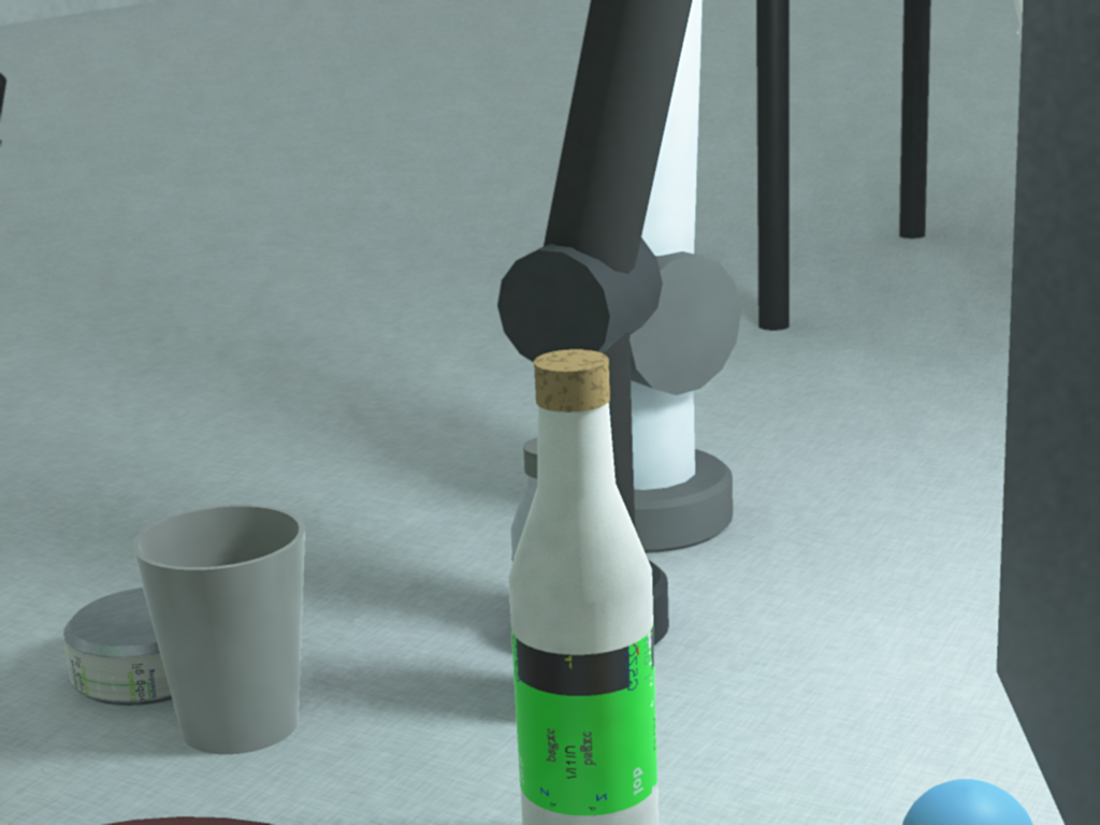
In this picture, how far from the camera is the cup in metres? 0.856 m, roughly.
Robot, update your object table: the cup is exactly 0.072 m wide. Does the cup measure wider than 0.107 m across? No.
